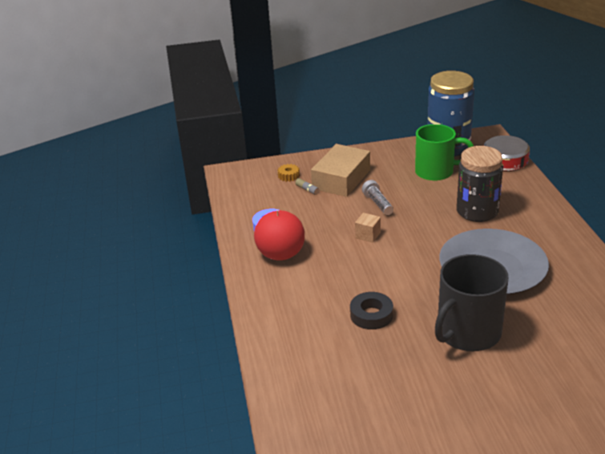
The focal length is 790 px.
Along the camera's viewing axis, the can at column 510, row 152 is 1461 millimetres out.
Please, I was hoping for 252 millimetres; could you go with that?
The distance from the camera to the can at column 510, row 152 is 1461 millimetres.
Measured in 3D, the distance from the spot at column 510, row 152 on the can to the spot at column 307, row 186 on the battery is 384 millimetres.
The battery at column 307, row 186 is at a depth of 1444 millimetres.
